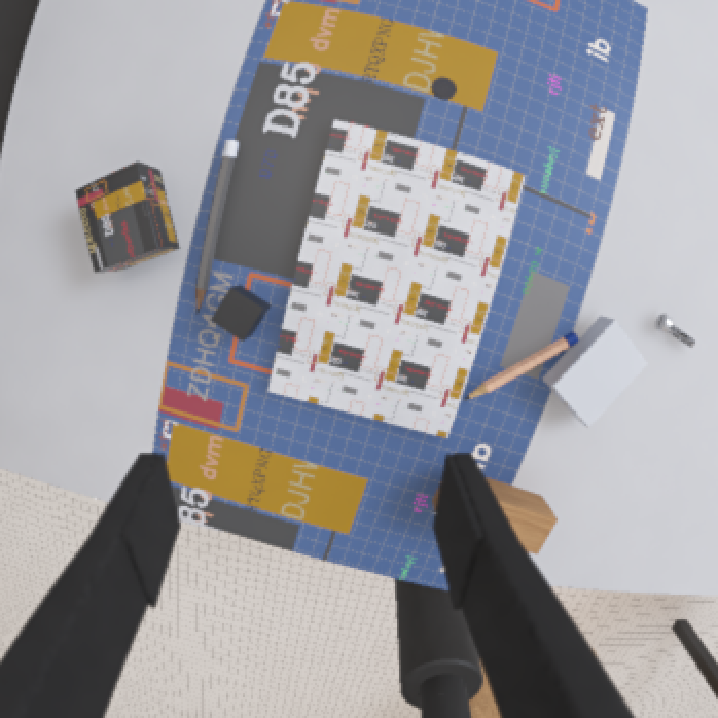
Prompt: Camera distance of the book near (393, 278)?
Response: Close to 13.3 in.

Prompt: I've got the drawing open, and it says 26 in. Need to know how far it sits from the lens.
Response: It's 26 in, as stated.

